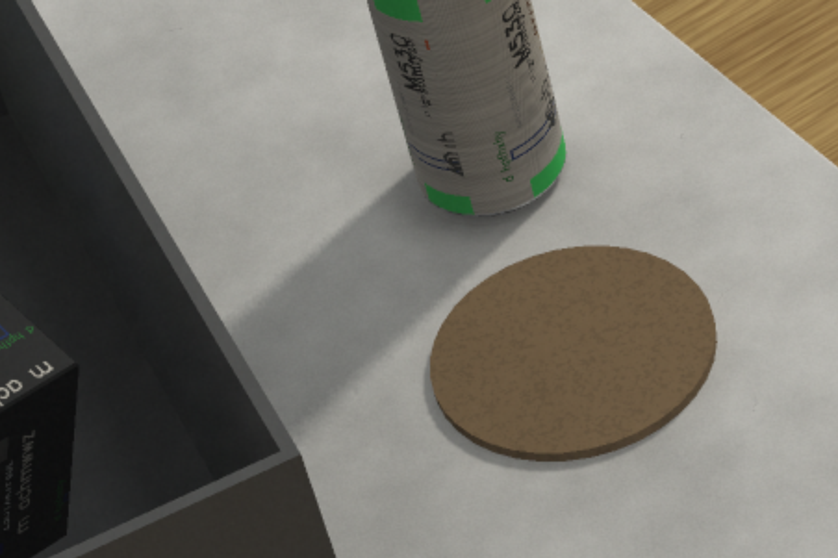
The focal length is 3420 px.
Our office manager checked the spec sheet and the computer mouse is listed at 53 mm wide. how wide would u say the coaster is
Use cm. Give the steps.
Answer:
Depth ≈ 112.0 cm
Endpoints: (433, 391), (713, 315)
Apparent size = sqrt((713 - 433)^2 + (391 - 315)^2) = 290 px
True size = depth * apparent size / focal length = 112.0 * 290 / 3420 = 9.5 cm
